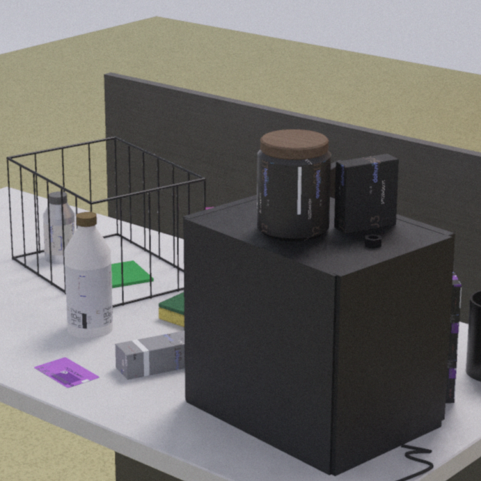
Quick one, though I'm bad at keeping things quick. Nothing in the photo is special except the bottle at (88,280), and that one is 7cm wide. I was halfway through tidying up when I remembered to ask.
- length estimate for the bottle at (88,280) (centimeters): 20
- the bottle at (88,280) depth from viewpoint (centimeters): 237
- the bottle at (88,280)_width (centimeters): 7
